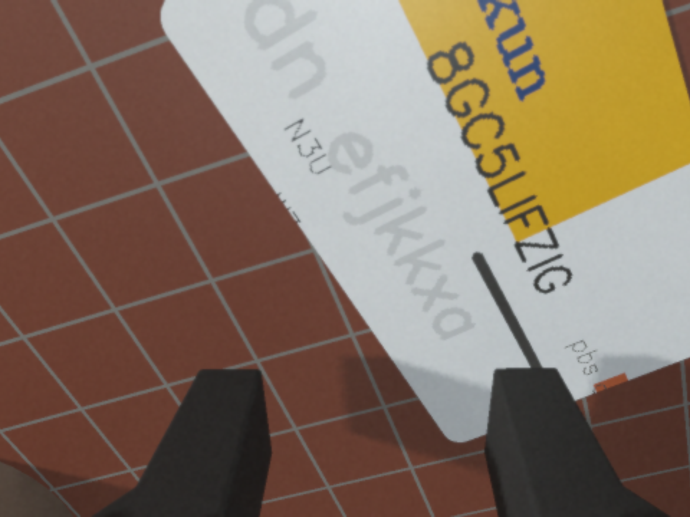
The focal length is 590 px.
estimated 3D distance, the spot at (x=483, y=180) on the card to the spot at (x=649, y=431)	6.2 centimeters.
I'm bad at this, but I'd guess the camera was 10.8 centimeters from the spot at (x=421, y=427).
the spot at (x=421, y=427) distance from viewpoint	10.7 centimeters.
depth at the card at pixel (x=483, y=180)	8.1 centimeters.
